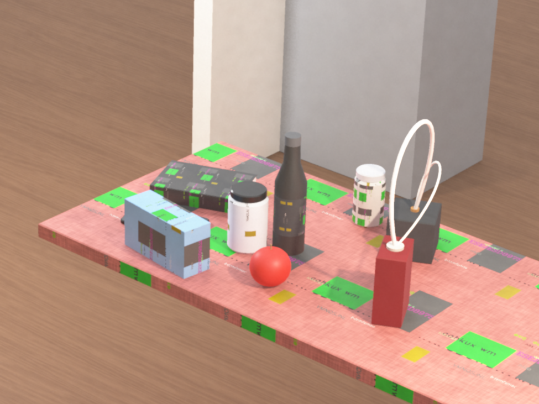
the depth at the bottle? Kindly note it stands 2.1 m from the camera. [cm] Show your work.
Depth = 210.0 cm (from the question)
Answer: 210.0 cm
